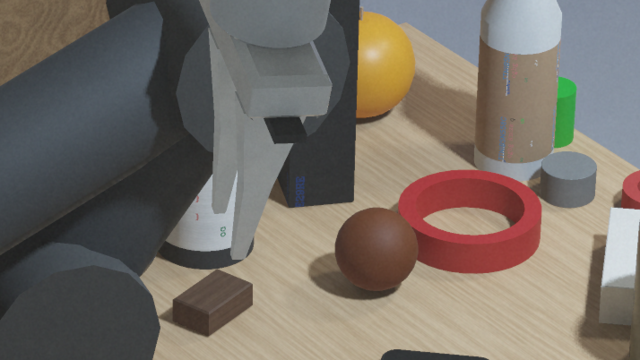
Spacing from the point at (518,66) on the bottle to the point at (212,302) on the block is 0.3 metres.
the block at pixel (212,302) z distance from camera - 2.52 metres
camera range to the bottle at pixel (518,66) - 2.66 metres
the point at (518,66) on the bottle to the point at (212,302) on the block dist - 0.3 metres
